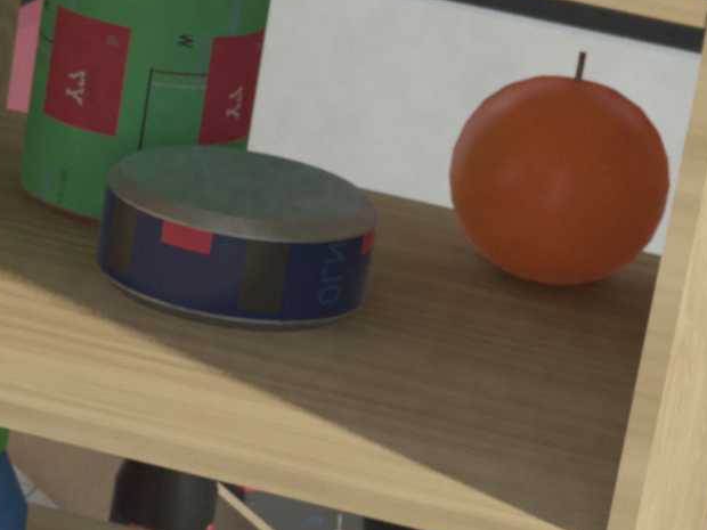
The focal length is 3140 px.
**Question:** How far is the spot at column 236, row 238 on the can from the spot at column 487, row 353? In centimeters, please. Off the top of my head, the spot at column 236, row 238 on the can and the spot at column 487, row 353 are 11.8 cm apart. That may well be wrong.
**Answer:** 8.9 cm.

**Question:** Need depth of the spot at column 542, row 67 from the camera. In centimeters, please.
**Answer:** 205.8 cm.

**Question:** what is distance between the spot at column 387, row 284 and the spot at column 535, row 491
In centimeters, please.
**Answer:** 17.3 cm.

